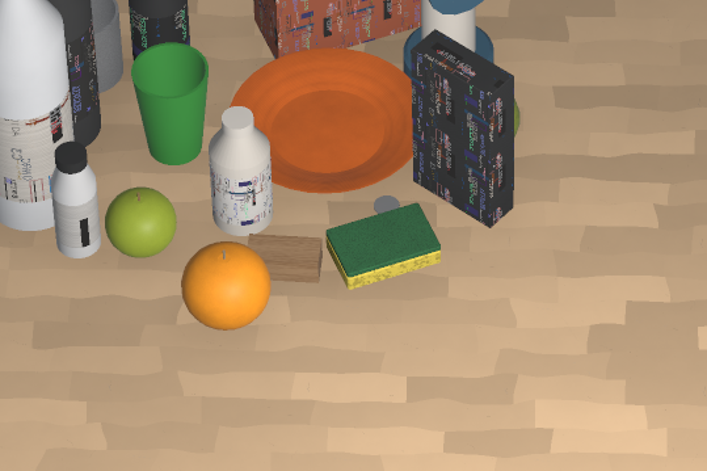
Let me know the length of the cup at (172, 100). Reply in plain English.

The span of the cup at (172, 100) along its longest direction is 0.12 meters.

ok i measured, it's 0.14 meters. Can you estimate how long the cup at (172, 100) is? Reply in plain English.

Along its longest axis, the cup at (172, 100) measures 0.14 meters.

